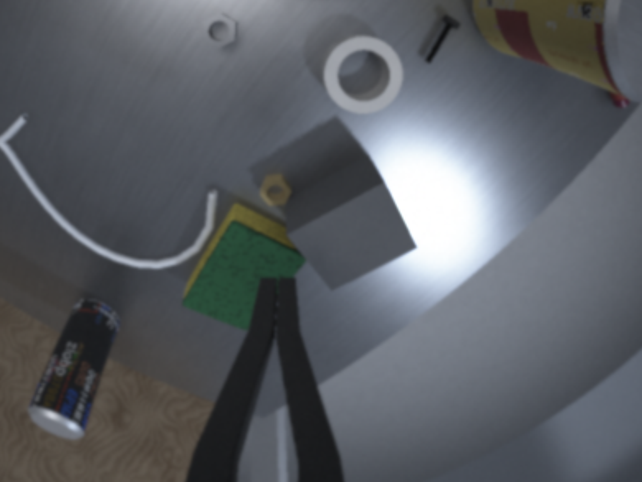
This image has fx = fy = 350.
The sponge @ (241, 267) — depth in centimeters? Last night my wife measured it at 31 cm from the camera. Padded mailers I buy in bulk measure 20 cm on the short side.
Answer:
31 cm
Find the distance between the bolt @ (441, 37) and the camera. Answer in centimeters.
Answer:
23 cm
